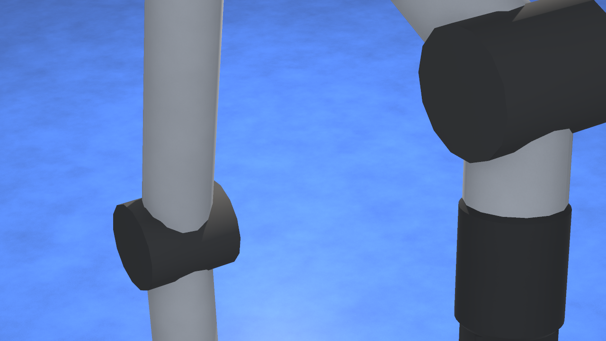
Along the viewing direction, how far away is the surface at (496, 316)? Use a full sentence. The surface at (496, 316) has a depth from the camera of 72.7 cm.
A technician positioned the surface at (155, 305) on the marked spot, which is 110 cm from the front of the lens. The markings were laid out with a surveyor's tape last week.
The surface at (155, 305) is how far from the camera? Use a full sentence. The surface at (155, 305) sits 110 cm from the camera.
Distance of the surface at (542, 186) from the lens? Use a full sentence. Seen from the camera, the surface at (542, 186) lies at a depth of 69 cm.
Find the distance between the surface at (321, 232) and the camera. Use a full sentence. The distance between the lens and the surface at (321, 232) is 145.1 cm.
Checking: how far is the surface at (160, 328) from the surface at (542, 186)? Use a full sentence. The direct distance between the surface at (160, 328) and the surface at (542, 186) works out to 49.9 cm.
